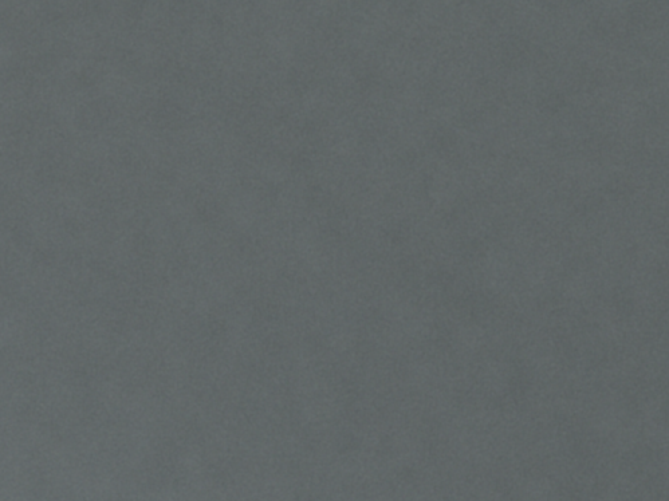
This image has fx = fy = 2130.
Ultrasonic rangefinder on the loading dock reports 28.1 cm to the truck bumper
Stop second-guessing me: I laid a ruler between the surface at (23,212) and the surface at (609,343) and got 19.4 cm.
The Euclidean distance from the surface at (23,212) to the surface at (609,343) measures 19.4 cm.
